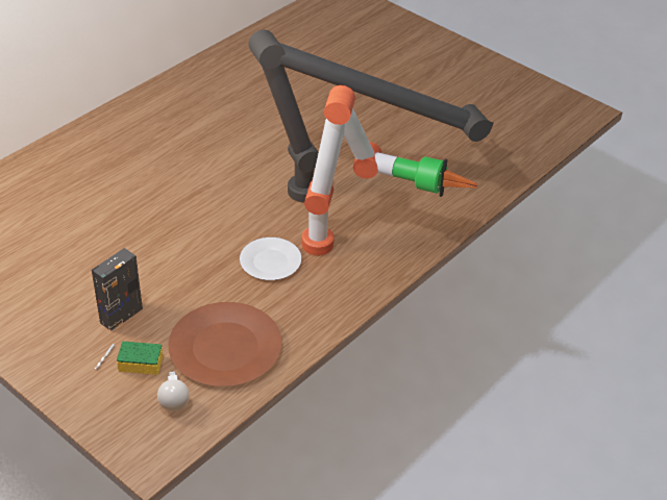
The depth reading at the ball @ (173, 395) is 2.27 m.
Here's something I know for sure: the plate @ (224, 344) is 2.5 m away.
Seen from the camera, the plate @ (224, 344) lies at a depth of 2.5 m.
